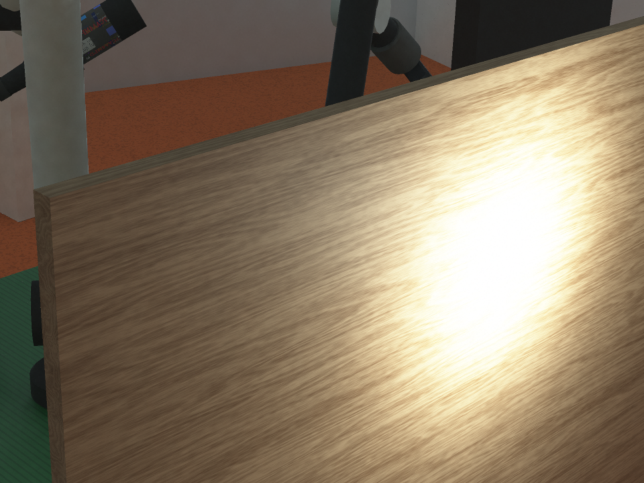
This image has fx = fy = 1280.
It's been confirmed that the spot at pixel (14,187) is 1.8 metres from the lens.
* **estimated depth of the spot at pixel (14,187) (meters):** 1.8
